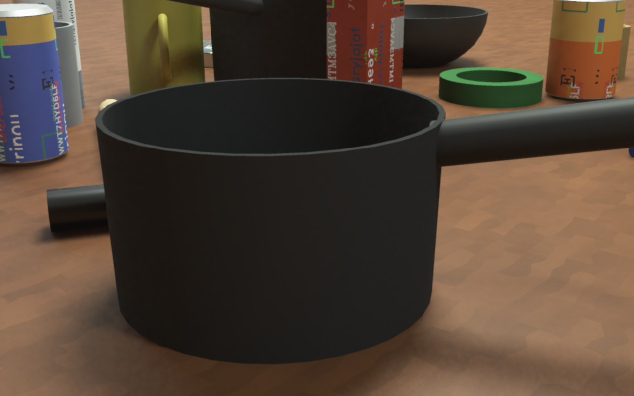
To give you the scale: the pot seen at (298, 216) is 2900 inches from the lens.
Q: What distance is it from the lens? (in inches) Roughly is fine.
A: It looks closer to 13 inches, so I'd double-check that 2900 inches.
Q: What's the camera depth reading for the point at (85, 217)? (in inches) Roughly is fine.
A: 19 inches
